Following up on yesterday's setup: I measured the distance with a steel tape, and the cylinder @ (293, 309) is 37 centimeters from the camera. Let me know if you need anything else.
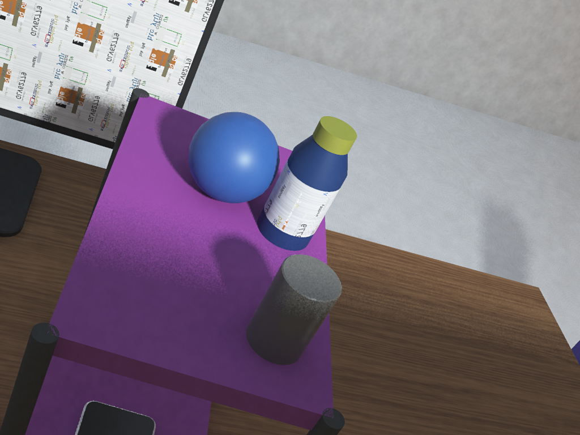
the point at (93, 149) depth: 182.9 centimeters.
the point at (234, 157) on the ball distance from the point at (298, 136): 189.6 centimeters.
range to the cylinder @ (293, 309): 37 centimeters.
